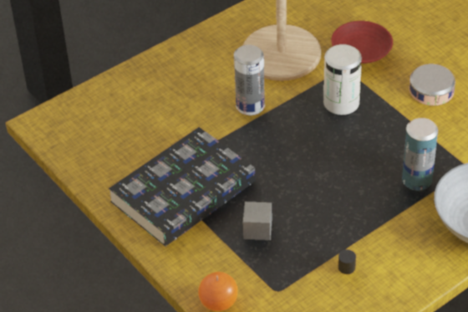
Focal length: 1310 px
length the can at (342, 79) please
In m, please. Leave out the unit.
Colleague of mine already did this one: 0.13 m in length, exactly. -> 0.13
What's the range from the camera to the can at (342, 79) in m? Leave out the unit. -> 2.33
